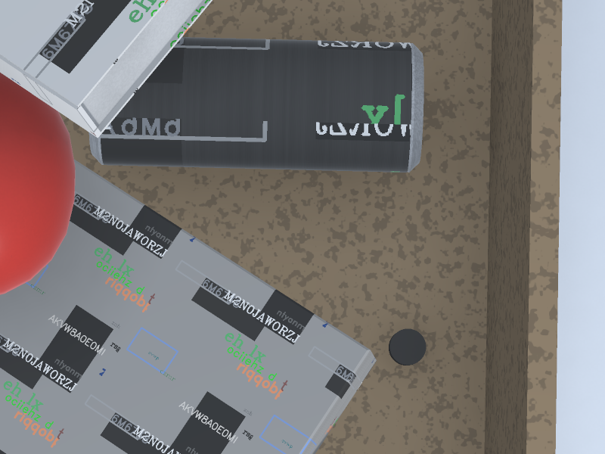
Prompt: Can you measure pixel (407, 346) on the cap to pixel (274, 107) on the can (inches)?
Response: Roughly 4.6 inches in a straight line.

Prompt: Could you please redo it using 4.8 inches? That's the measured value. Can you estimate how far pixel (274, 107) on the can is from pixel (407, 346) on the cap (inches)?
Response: The stated value is 4.8 inches.

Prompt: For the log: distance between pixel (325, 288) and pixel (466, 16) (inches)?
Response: It comes to 5.4 inches.

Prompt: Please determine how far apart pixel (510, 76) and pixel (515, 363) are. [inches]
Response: It comes to 4.8 inches.

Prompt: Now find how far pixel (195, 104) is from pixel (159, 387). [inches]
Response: Straight line: 5.8 inches.

